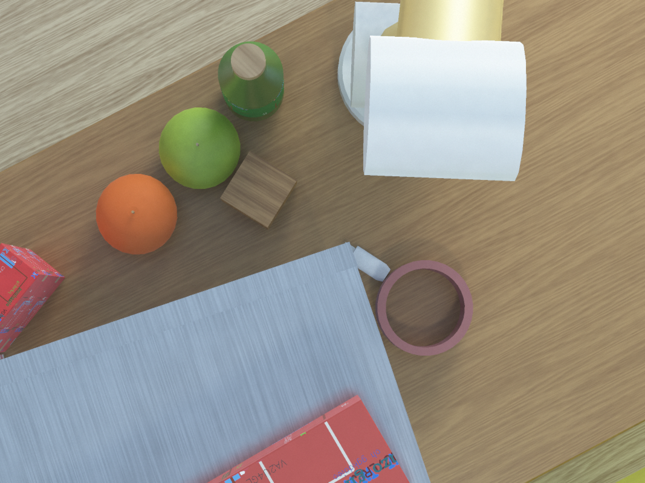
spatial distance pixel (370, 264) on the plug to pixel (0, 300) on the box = 0.38 m
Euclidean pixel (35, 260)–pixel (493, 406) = 0.47 m
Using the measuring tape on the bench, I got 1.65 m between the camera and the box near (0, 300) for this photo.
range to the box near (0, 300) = 1.65 m
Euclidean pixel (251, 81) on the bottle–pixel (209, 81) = 0.21 m
